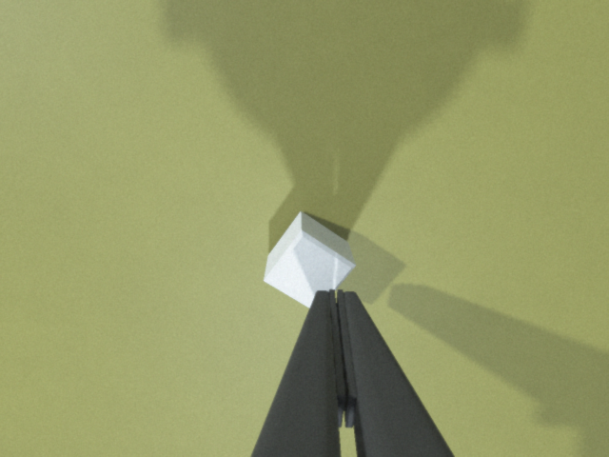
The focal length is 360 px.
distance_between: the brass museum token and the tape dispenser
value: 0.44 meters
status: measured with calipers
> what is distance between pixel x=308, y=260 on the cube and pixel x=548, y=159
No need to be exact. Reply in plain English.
Taking depth into account, pixel x=308, y=260 on the cube and pixel x=548, y=159 are 0.09 meters apart.
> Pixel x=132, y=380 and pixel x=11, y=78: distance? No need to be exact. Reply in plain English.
The Euclidean distance from pixel x=132, y=380 to pixel x=11, y=78 measures 0.12 meters.
